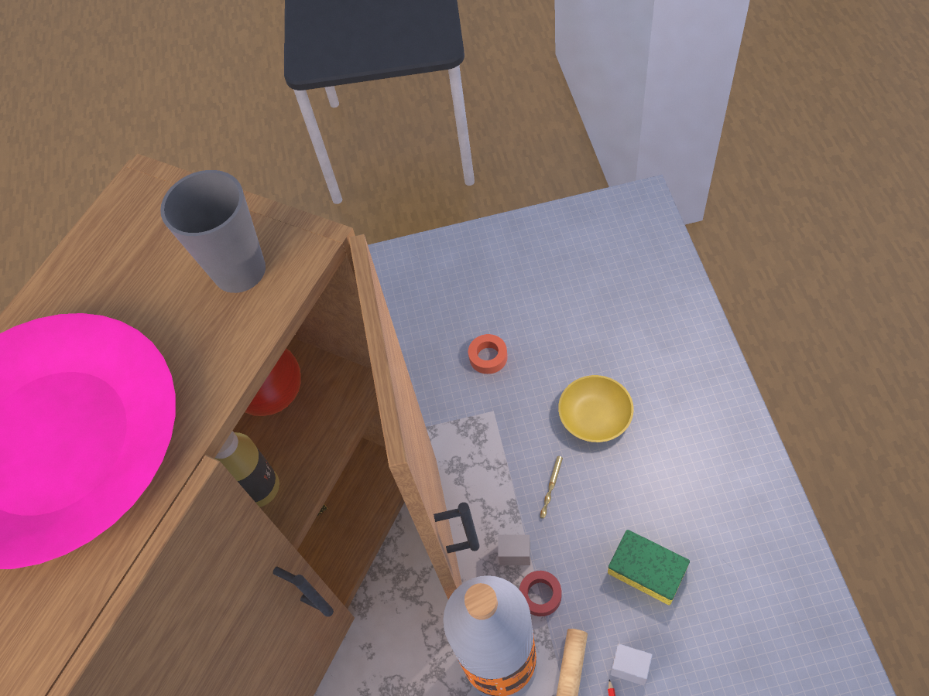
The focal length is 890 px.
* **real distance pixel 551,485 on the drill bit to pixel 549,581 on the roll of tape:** 0.135 m.
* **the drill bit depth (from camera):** 1.194 m.
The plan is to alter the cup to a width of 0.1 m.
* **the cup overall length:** 0.103 m.
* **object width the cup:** 0.059 m.
